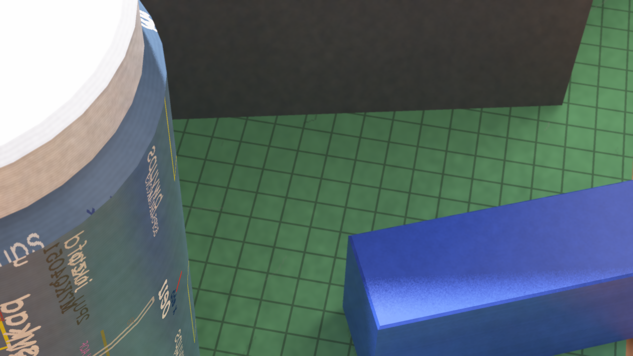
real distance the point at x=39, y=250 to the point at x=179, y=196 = 50 mm
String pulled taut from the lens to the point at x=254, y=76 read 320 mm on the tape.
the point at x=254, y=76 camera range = 320 mm
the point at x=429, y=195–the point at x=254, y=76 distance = 56 mm
